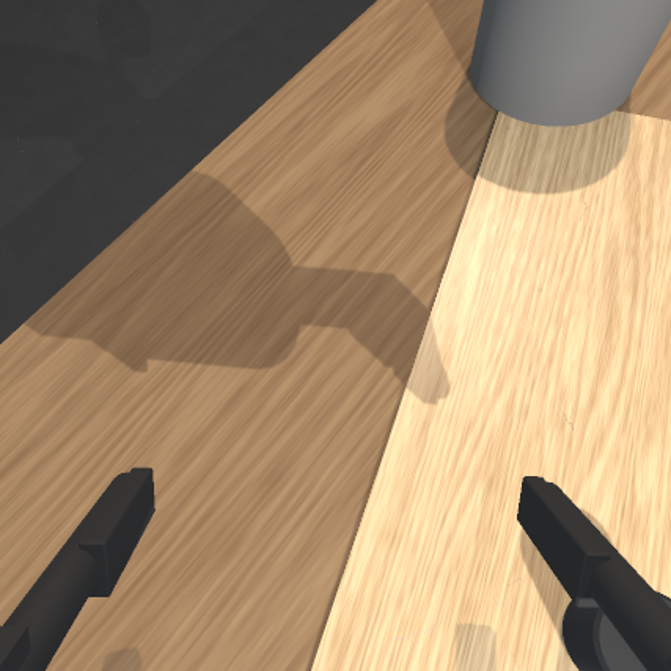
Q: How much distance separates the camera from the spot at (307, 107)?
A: 310 millimeters
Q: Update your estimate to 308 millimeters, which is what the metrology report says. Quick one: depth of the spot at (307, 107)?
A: 308 millimeters
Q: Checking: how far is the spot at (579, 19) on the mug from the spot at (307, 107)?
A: 142 millimeters
